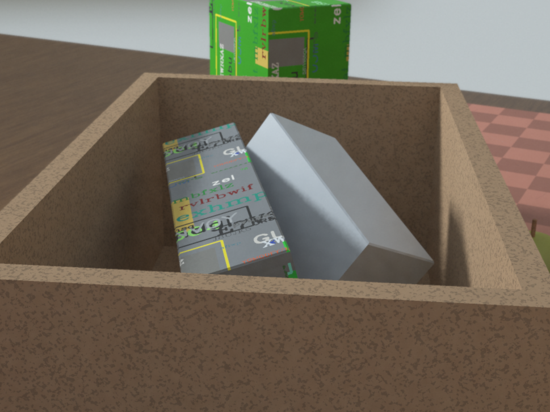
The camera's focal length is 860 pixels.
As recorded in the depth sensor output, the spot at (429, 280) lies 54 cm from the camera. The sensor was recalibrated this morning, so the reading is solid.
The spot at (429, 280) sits 54 cm from the camera.
